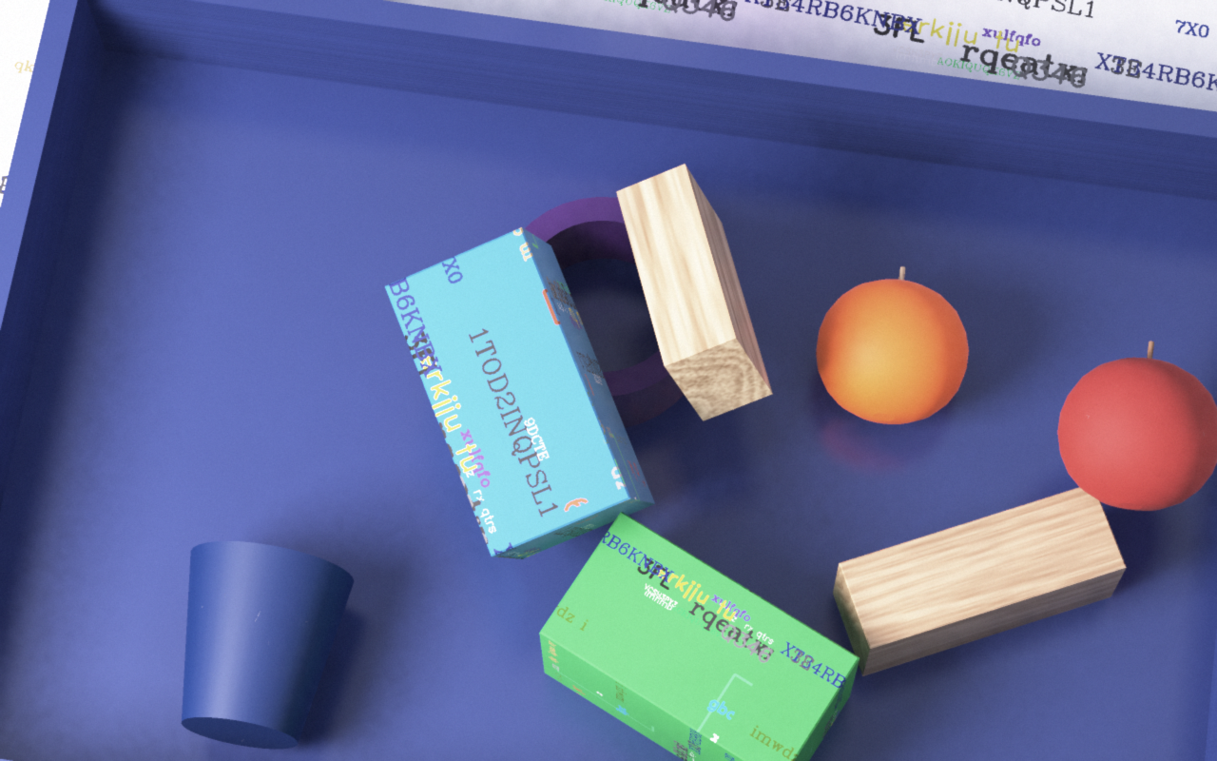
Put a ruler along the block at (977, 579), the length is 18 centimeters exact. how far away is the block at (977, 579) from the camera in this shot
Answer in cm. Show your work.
Real size = 18.0 cm (as stated)
Endpoints: (843, 622), (1114, 535)
Apparent size = sqrt((1114 - 843)^2 + (622 - 535)^2) = 285 px
Focal length: about 3070 px
Distance = focal length * real size / apparent size = 3070 * 18.0 / 285 = 193.9 cm
